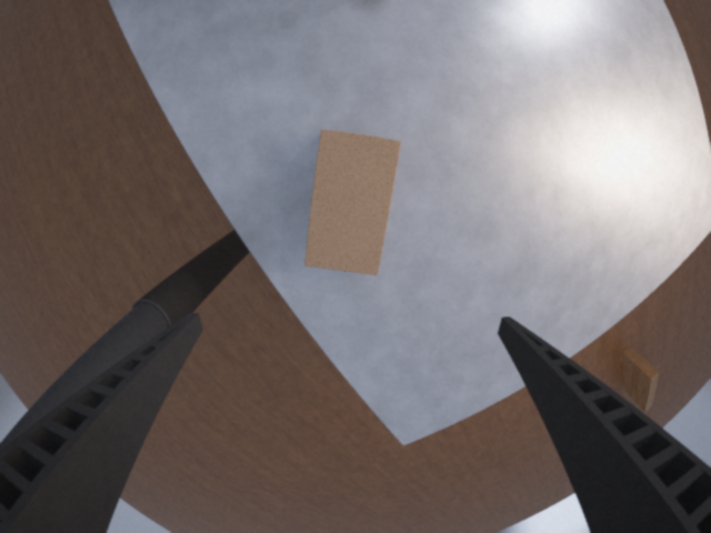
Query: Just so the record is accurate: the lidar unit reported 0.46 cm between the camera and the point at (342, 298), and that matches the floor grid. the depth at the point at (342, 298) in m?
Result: It looks closer to 0.455 m, so I'd double-check that 0.46 cm.
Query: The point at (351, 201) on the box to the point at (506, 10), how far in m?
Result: About 0.382 m
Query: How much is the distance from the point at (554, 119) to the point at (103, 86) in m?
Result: About 1.724 m
